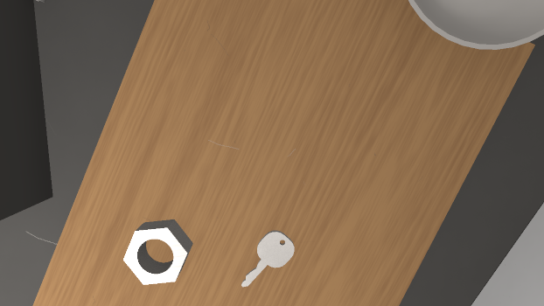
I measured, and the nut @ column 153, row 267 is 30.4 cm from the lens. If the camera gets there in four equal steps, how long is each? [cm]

That comes to 7.6 centimeters.

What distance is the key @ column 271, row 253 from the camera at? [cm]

Along the camera's viewing axis, the key @ column 271, row 253 is 30.9 centimeters out.

